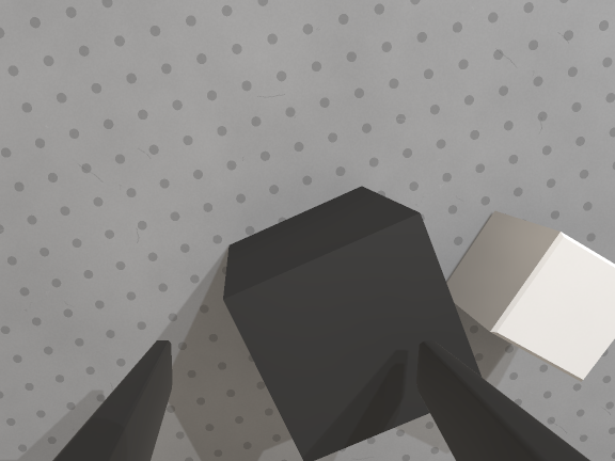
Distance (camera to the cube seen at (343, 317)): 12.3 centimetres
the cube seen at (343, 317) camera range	12.3 centimetres
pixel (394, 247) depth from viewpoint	12.1 centimetres
